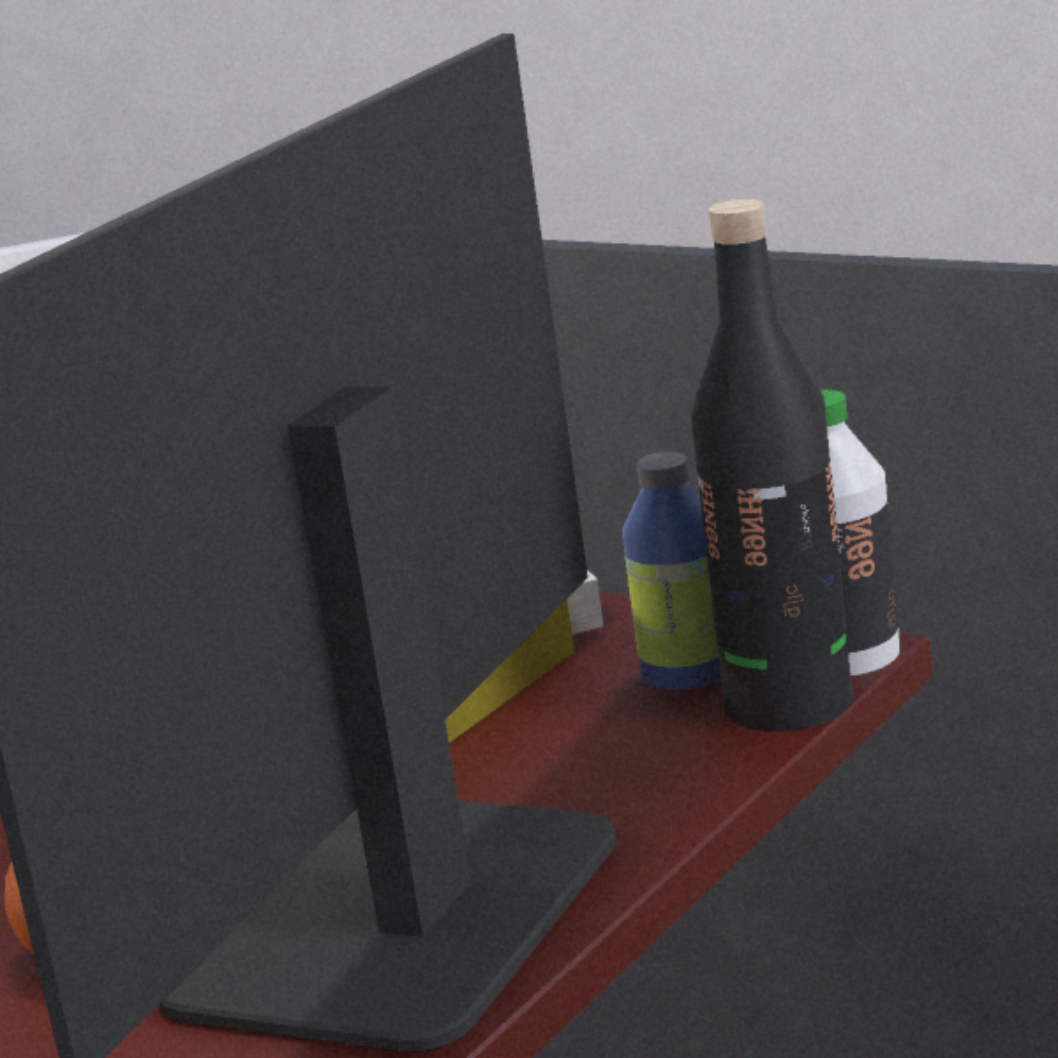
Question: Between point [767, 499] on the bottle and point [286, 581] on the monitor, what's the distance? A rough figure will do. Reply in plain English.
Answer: The 3D distance between point [767, 499] on the bottle and point [286, 581] on the monitor comes to 32 centimetres.

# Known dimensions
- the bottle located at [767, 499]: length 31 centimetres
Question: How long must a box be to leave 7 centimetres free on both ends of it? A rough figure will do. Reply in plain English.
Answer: Going by the figure you gave, it's 45 centimetres.

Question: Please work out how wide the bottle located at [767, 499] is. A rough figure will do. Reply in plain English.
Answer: For the bottle located at [767, 499], the width is 8 centimetres.

